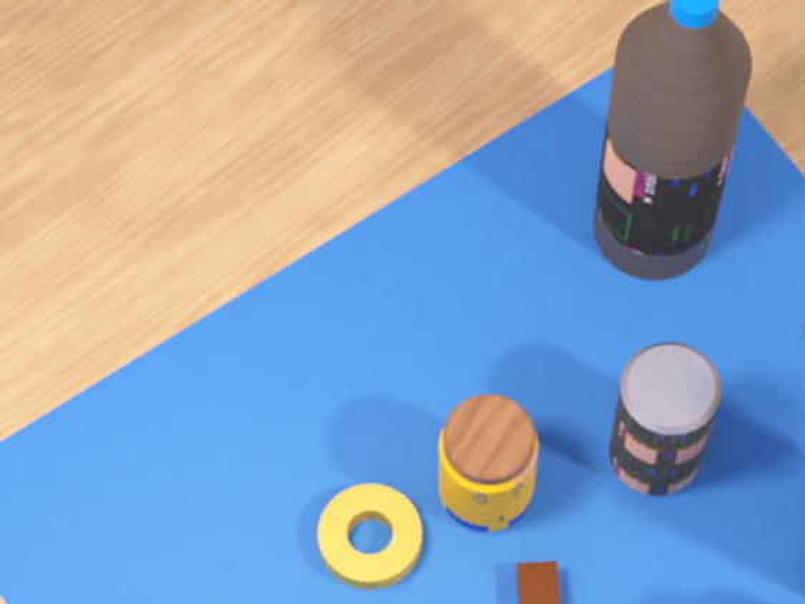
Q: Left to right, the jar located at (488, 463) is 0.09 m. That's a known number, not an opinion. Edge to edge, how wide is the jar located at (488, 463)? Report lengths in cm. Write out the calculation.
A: Actual span = 9.0 cm (your figure)
Answer: 9.0 cm
